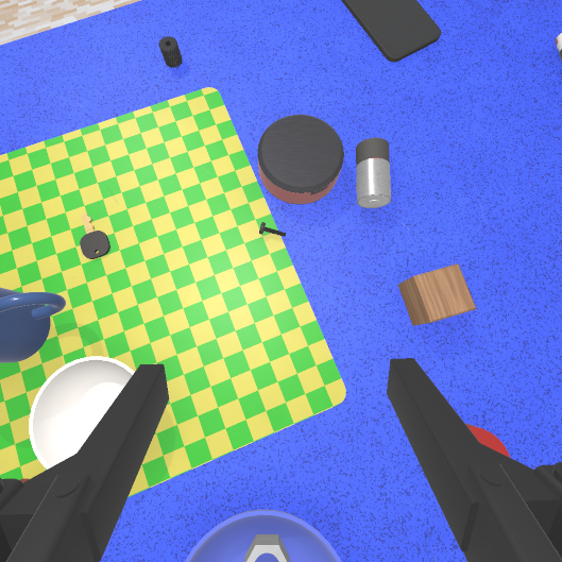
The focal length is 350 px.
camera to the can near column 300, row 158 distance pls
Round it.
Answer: 33cm
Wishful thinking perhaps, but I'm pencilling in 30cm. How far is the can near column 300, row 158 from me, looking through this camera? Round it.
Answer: 33cm
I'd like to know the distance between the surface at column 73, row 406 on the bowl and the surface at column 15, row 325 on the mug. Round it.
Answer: 9cm
